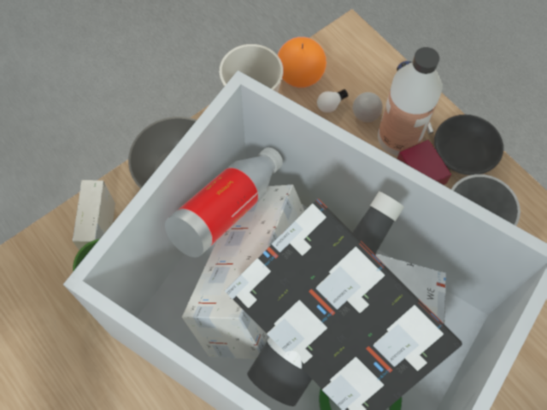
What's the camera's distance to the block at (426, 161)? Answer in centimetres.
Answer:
93.8cm
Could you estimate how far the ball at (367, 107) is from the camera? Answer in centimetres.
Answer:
96.3cm
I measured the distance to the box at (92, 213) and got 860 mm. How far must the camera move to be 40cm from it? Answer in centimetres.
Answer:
46cm
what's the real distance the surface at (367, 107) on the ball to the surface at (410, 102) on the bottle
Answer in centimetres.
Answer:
11.6cm
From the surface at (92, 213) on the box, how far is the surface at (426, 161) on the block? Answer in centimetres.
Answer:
44.8cm
